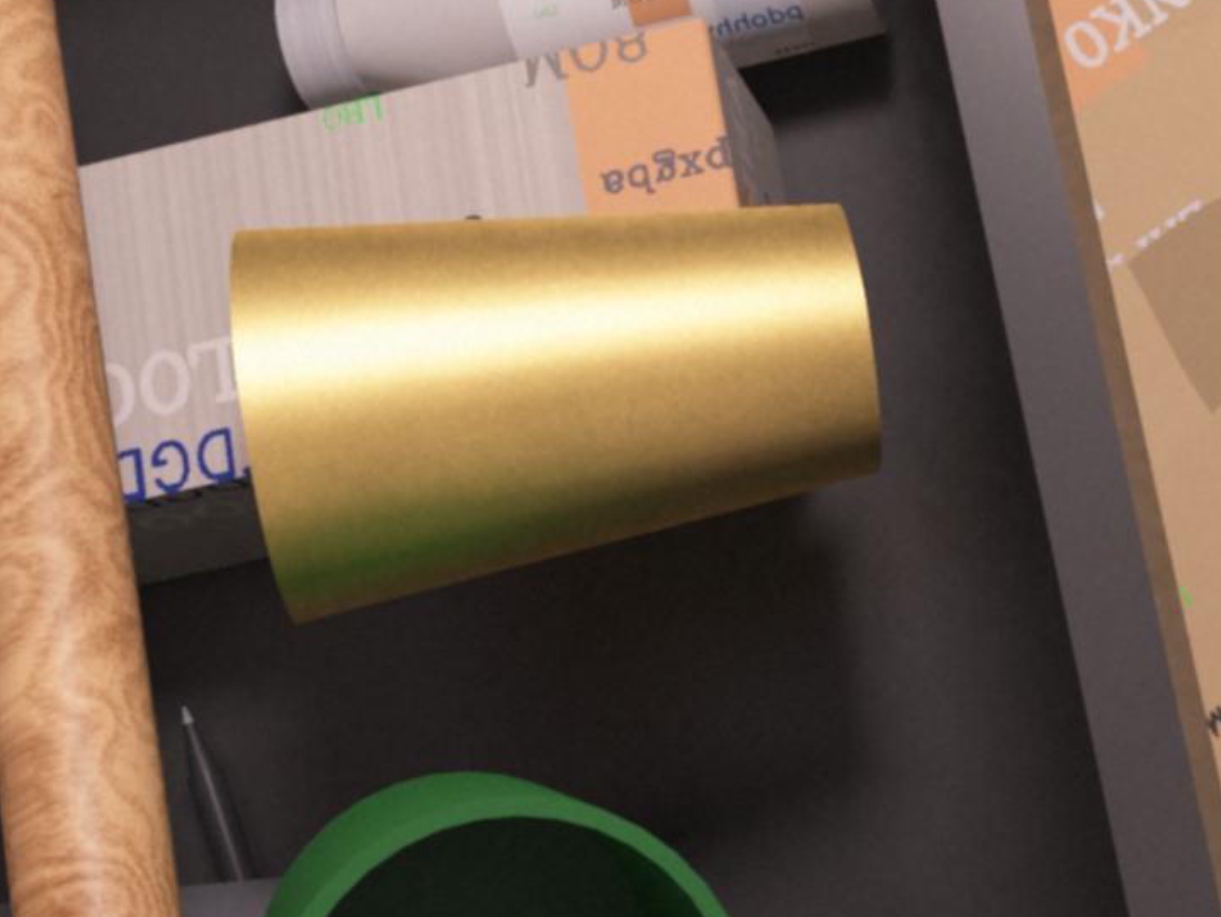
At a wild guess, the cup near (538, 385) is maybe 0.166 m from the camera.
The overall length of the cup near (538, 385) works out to 0.108 m.
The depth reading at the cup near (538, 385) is 0.462 m.
